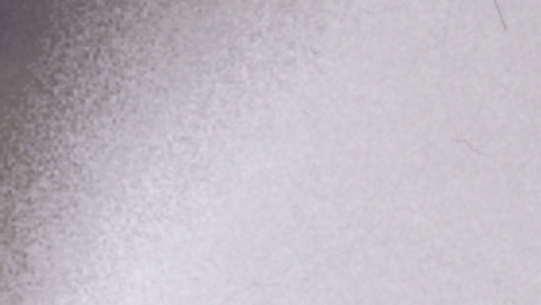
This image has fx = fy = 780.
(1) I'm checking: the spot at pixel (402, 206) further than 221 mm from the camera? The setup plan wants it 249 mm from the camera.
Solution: No
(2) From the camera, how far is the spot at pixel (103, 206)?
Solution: About 168 mm.
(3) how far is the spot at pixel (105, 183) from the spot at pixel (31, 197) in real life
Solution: Around 17 mm.
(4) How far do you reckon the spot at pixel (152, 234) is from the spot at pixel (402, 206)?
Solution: approx 55 mm
